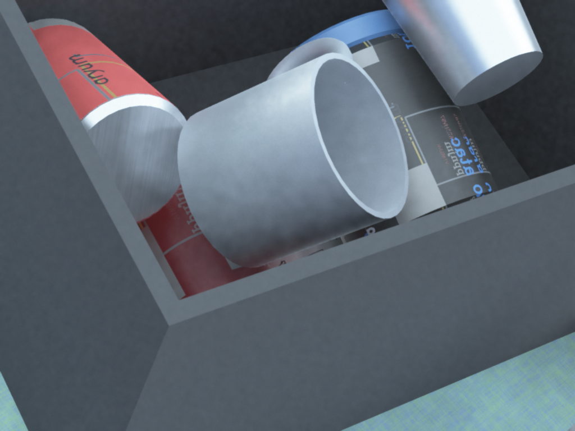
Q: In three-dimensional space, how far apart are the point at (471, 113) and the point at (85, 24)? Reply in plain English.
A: About 28.1 centimetres.
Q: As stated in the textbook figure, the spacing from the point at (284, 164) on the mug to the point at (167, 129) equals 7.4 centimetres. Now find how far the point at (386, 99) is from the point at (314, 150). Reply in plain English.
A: I get 10.2 centimetres.
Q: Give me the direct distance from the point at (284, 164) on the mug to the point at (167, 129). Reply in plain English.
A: Straight line: 7.4 centimetres.
